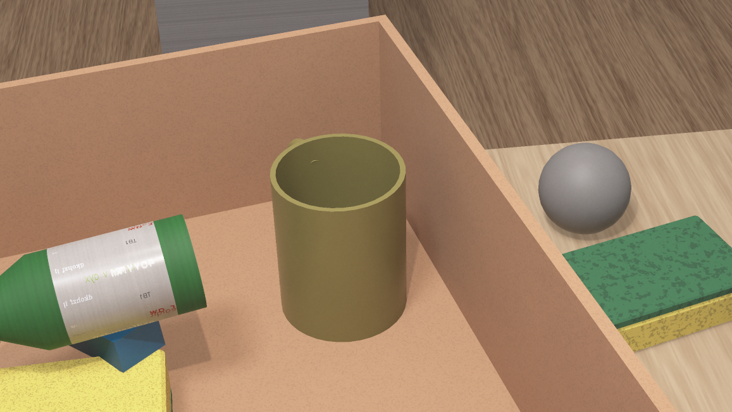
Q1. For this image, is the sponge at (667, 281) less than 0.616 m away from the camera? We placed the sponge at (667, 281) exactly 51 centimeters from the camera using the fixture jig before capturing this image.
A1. yes

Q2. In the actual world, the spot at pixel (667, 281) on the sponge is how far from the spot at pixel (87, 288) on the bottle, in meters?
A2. 0.241 m

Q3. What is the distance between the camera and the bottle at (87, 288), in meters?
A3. 0.441 m

